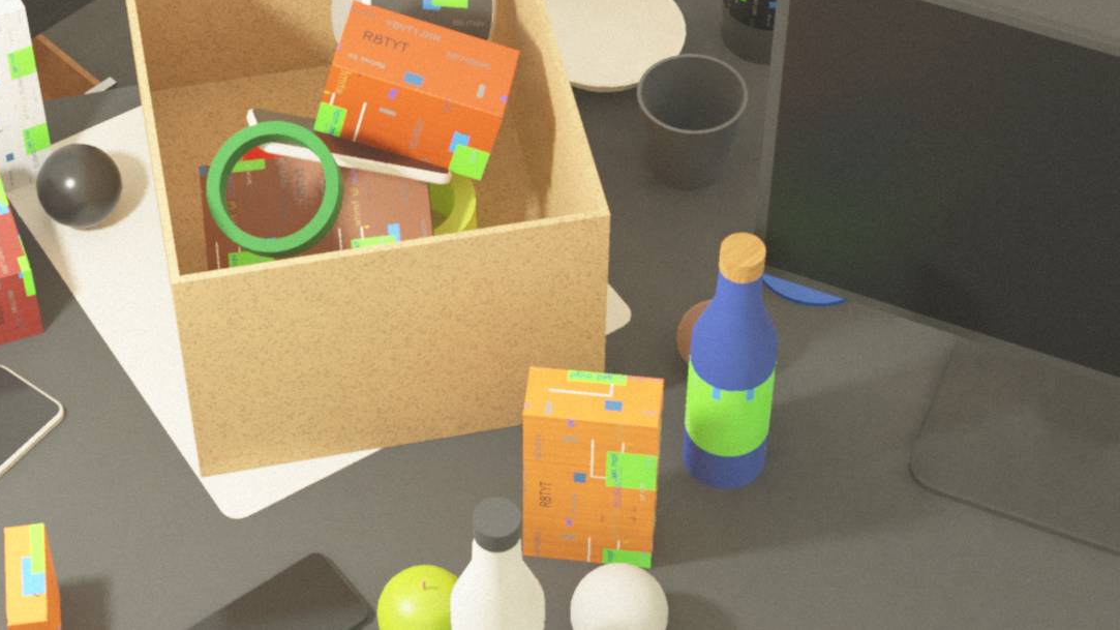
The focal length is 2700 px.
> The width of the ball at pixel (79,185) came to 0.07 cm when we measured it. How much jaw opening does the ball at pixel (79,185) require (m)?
It looks closer to 0.07 metres, so I'd double-check that 0.07 cm.
